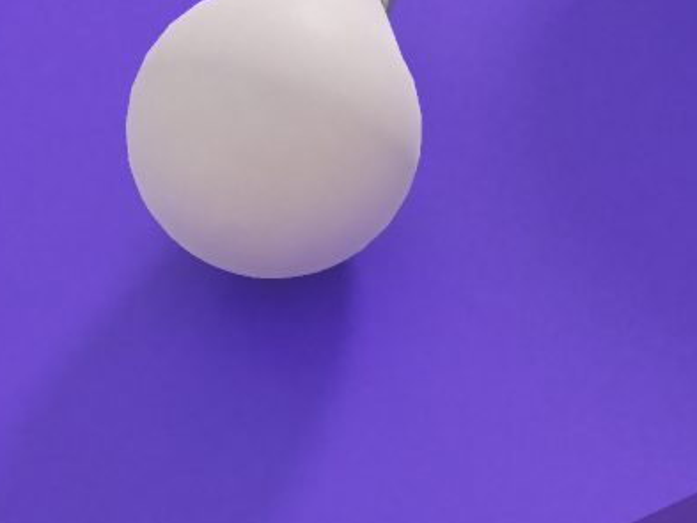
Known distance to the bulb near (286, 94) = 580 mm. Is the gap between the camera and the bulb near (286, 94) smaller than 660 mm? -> Yes.
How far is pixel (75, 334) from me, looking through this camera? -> Depth: 614 mm.
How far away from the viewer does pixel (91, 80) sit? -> That's 659 mm.
